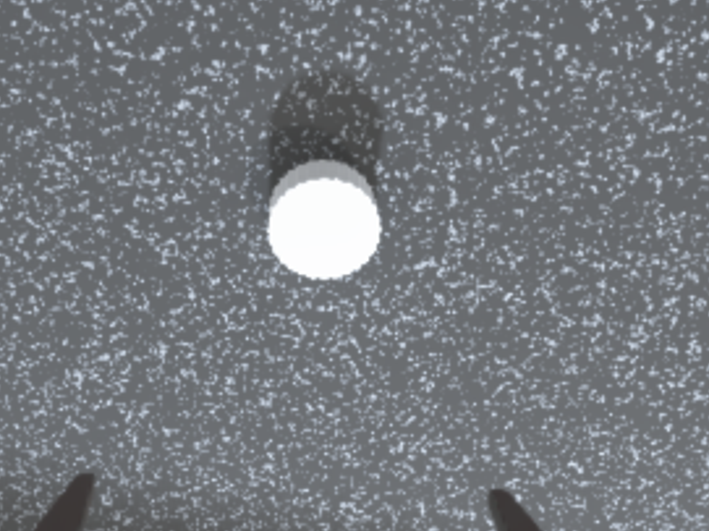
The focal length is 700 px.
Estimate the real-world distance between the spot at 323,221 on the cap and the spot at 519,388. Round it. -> 0.11 meters
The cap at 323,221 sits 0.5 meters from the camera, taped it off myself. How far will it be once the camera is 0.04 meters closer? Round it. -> That would be 0.46 meters.
